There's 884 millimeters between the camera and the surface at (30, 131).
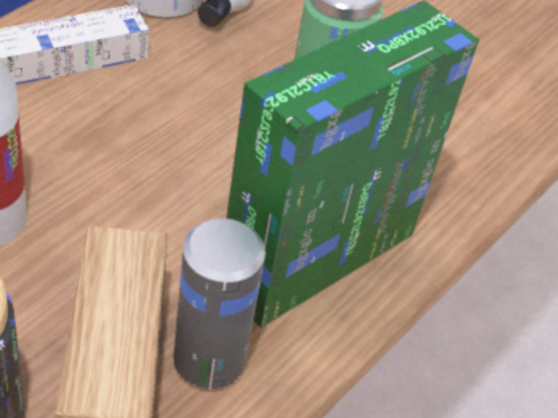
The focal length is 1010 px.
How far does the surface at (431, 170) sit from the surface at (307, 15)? I get 180 millimeters.
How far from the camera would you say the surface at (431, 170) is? The depth is 796 millimeters.
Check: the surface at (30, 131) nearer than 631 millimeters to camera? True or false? False.
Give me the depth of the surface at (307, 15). The camera is 867 millimeters from the surface at (307, 15).
